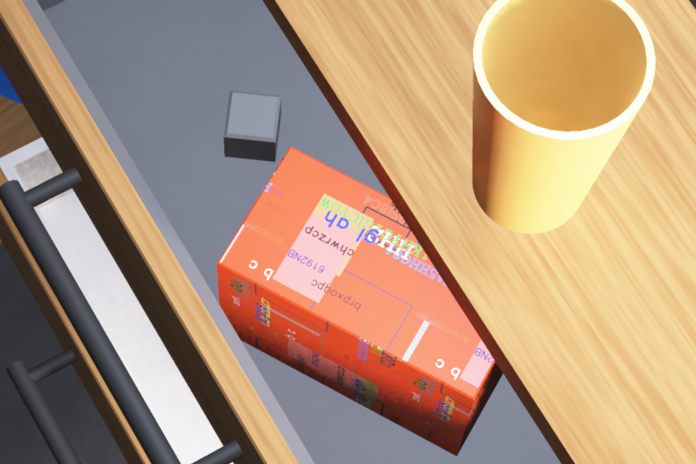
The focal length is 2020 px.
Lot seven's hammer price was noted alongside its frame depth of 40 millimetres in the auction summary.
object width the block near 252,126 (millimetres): 25
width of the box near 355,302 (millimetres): 123
